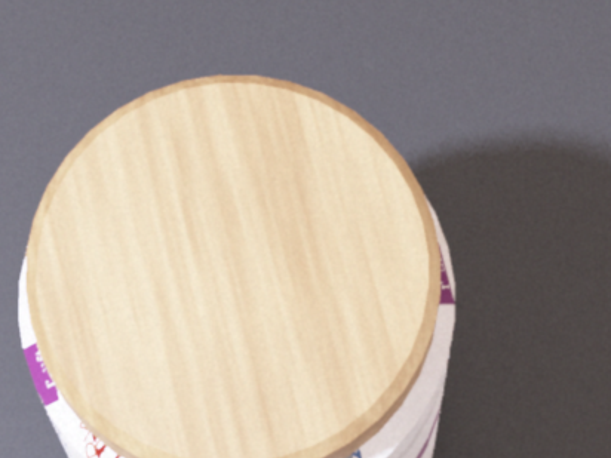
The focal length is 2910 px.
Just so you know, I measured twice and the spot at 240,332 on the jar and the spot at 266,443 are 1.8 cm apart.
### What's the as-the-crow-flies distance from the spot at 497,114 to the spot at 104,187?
15.2 cm

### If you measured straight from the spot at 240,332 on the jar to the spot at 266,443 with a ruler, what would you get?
1.8 cm

